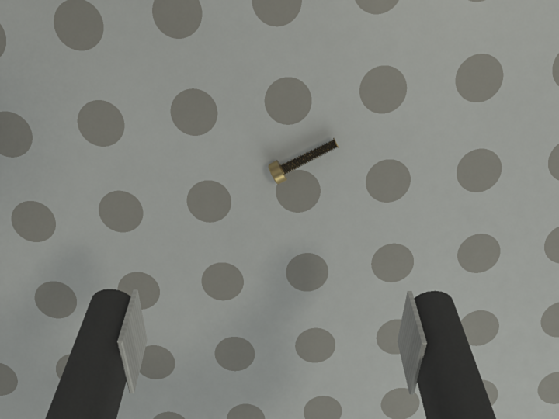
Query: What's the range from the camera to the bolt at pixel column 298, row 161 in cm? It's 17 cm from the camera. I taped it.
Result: 17
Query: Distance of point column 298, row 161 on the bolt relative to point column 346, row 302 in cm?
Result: 6
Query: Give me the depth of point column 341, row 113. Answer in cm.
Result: 17
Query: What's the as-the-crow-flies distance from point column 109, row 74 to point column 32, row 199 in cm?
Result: 5
